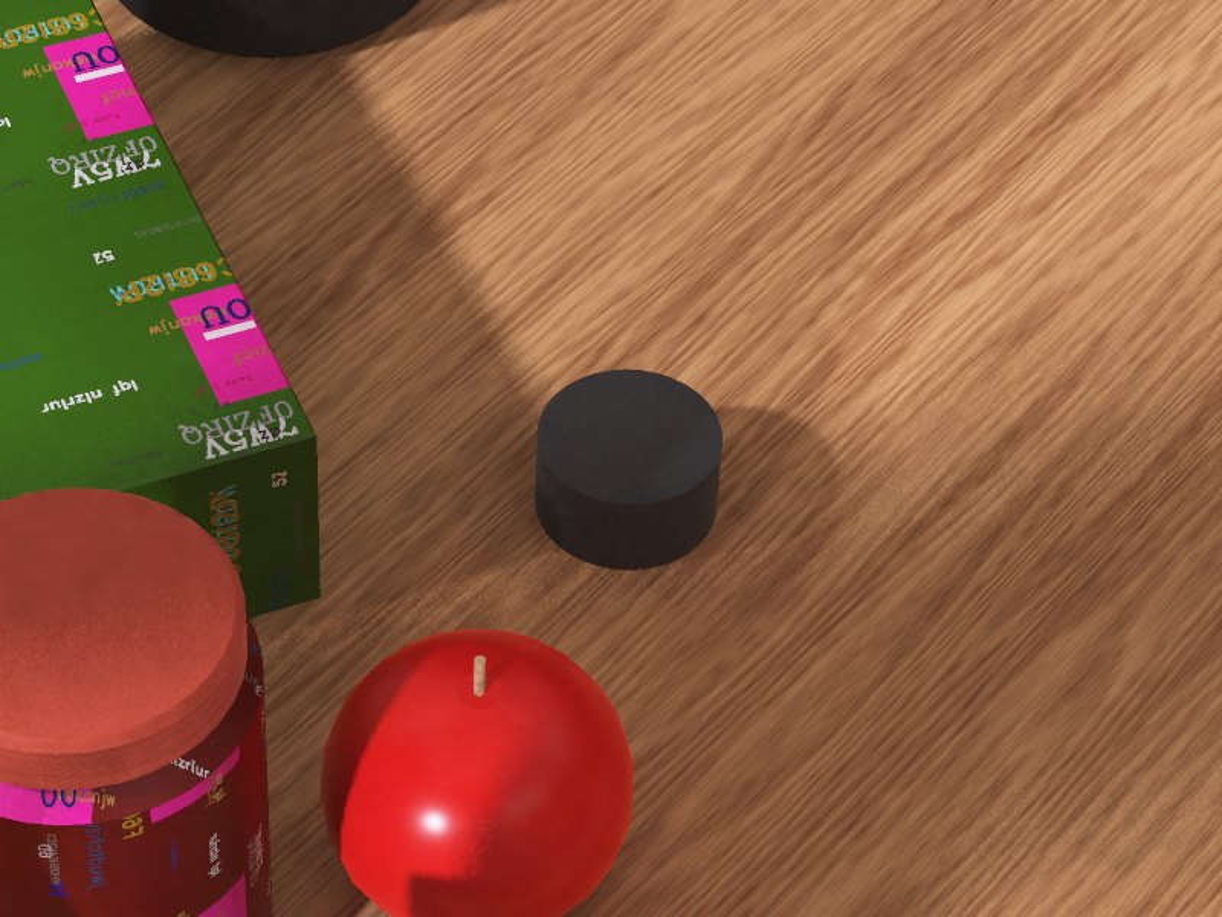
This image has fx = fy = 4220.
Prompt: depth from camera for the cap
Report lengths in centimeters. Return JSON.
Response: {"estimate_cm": 98.9}

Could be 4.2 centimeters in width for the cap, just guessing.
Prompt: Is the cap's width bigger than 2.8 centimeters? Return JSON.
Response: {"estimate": true}

